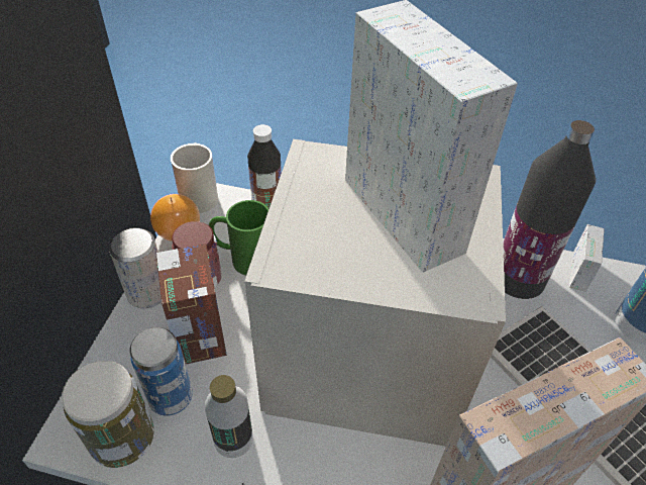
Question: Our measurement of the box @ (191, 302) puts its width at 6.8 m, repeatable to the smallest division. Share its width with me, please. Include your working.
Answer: 6.8 m can't be right, so I'll go by the picture.
Depth ≈ 77.7 cm
Edge pixels: (164, 309), (216, 300)
Size in pixels = √((216 - 164)² + (309 - 300)²) = 53 px
Focal length ≈ 590 px
True size = depth · size in pixels / focal length = 77.7 · 53 / 590 = 7.0 cm
